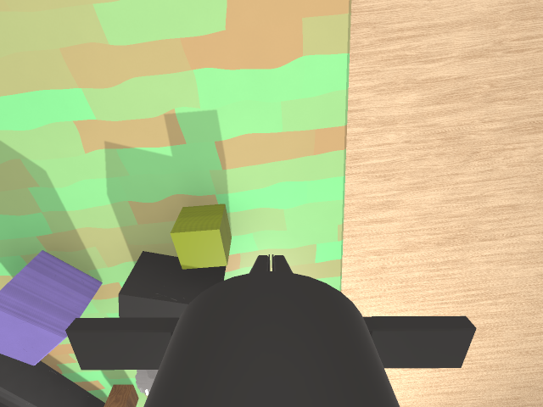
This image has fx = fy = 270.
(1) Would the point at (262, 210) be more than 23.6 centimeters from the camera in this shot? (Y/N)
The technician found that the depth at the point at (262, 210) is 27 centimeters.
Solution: Y
